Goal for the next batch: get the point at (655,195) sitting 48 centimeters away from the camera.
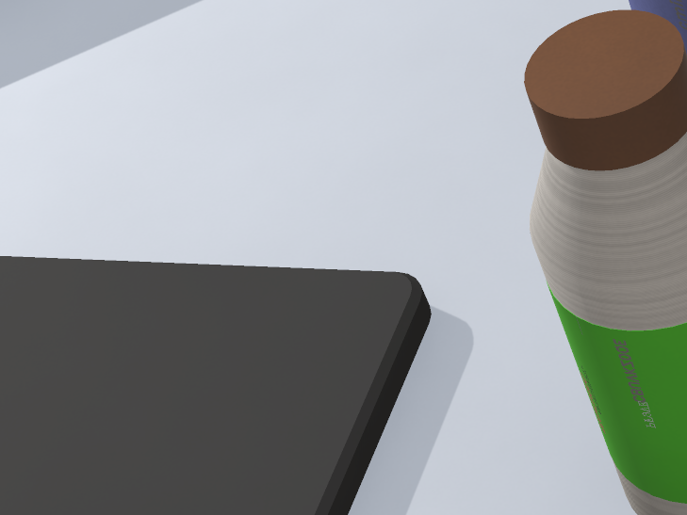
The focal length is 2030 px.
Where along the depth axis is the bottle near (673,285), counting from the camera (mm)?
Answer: 376
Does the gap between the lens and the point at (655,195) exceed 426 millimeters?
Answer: No
